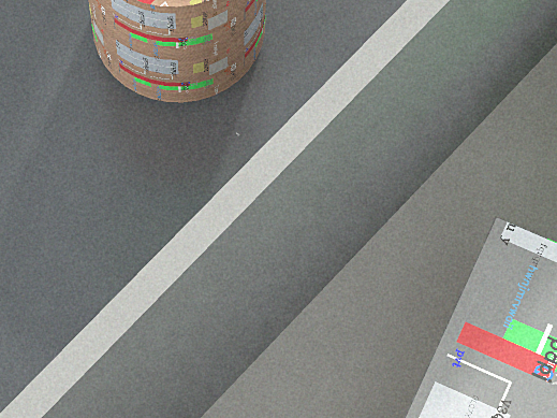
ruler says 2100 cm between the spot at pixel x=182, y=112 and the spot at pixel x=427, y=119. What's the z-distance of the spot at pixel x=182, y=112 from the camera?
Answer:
115.4 cm
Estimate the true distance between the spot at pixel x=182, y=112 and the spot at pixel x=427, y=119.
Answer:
2100 cm can't be right. It looks like about 15.5 cm.
